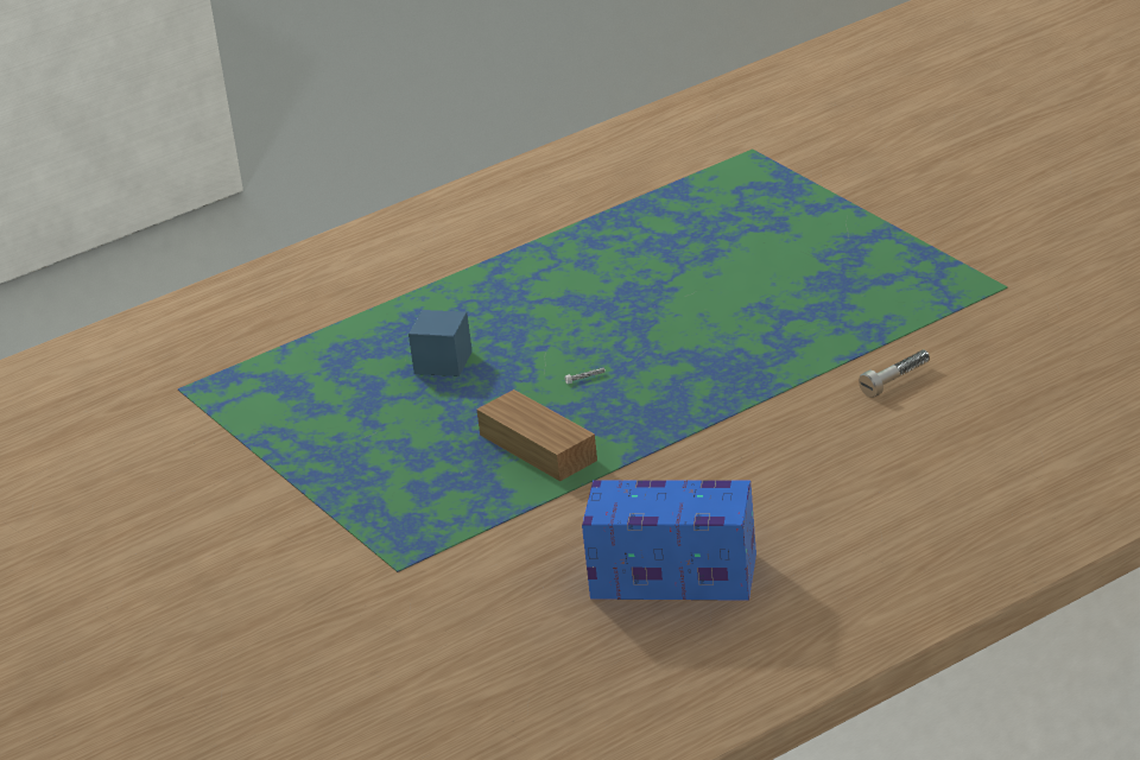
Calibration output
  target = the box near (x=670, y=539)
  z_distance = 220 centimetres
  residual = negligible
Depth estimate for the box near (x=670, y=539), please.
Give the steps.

Distance ≈ 220.0 cm (your figure)
Answer: 220.0 cm
